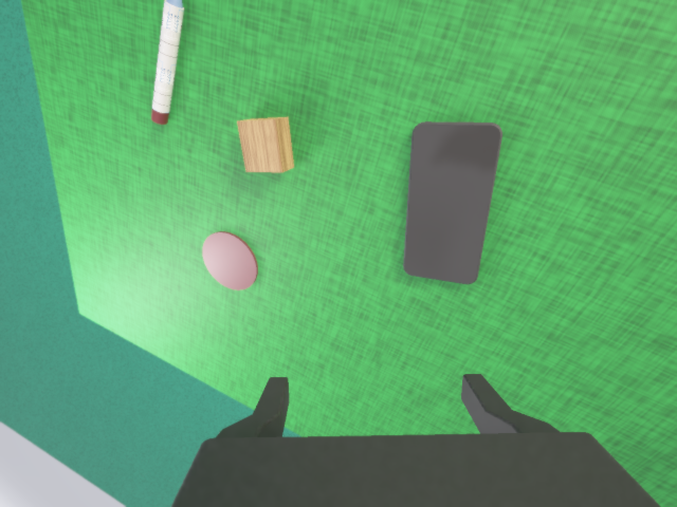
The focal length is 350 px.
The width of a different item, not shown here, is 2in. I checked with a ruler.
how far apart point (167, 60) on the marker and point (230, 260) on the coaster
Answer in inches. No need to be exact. 9
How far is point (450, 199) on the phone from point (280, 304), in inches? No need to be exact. 10
